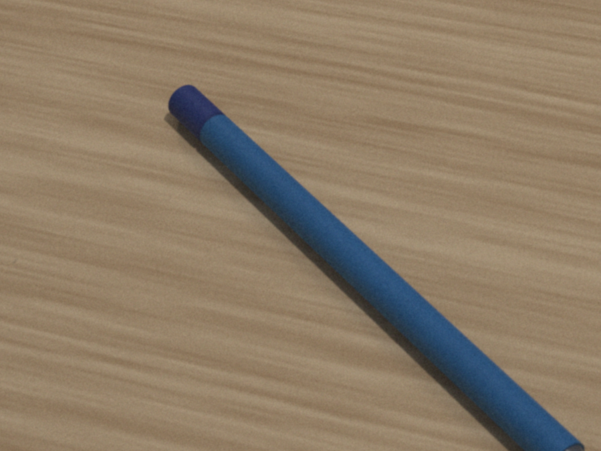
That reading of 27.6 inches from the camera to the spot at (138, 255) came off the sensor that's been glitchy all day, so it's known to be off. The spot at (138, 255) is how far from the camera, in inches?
about 13.9 inches
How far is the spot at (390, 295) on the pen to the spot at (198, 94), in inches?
about 2.9 inches
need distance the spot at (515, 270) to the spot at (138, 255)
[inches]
about 3 inches
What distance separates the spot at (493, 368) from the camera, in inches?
about 12.5 inches
